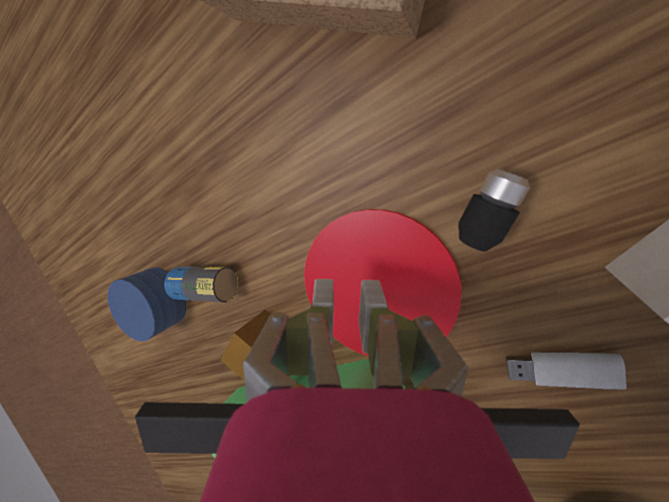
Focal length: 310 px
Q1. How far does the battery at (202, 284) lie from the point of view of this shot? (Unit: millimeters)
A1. 219 mm

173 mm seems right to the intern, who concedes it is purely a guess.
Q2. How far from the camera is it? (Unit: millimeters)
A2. 219 mm

